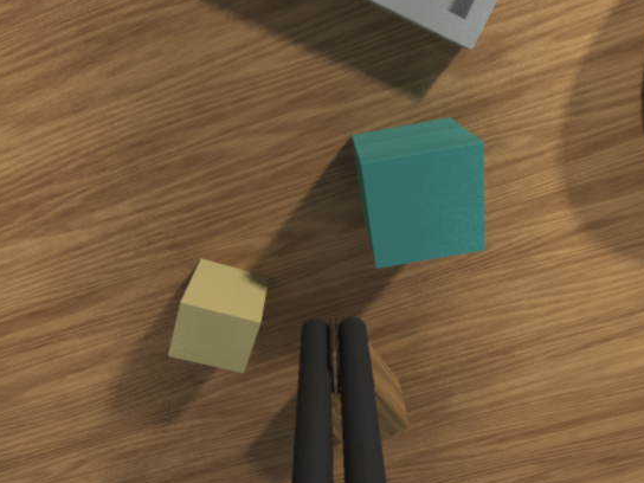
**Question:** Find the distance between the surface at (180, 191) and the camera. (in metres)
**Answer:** 0.197

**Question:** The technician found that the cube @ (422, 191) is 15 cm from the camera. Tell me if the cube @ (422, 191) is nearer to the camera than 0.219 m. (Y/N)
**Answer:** Y.

